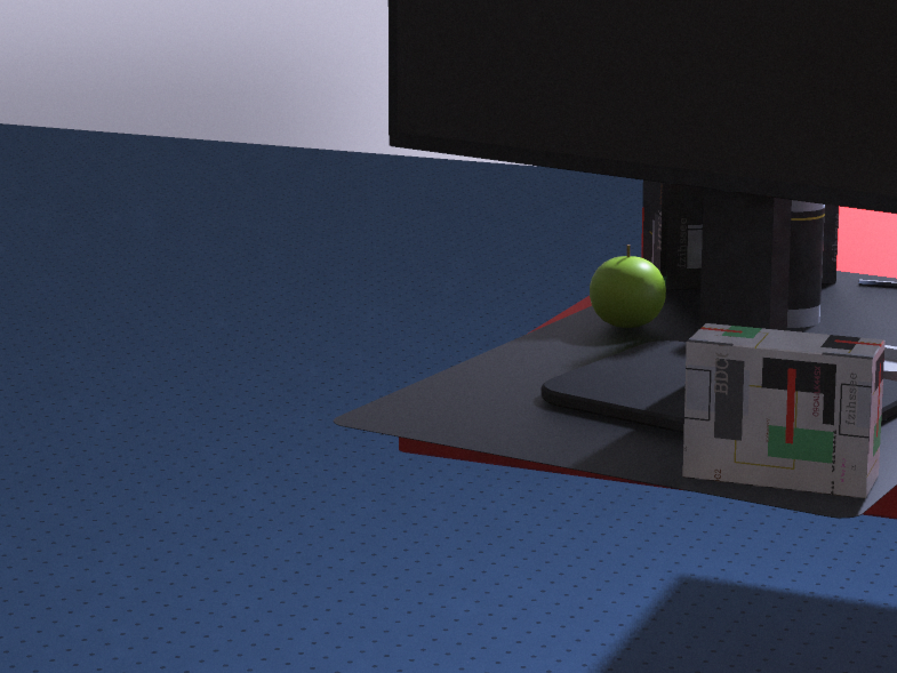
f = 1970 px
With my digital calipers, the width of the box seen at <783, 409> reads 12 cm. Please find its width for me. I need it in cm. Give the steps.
Physical size ≈ 12.0 cm (your figure)
Answer: 12.0 cm
